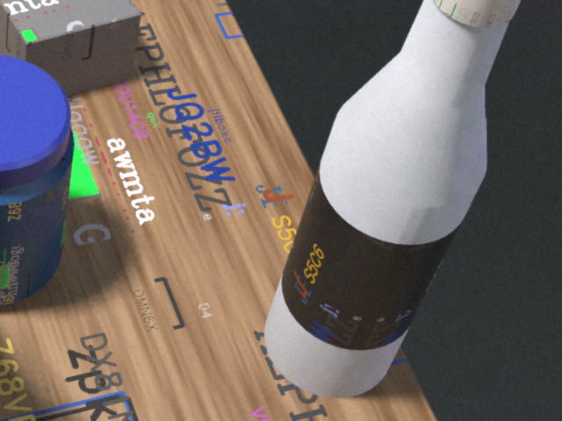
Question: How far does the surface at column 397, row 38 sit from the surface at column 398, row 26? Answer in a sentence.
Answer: A straight line from the surface at column 398, row 26 to the surface at column 397, row 38 would be 21 millimeters long.

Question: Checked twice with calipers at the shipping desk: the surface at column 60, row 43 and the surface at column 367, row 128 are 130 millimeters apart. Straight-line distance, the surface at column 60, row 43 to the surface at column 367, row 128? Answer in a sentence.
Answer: The segment joining the surface at column 60, row 43 and the surface at column 367, row 128 has a length of 130 millimeters.

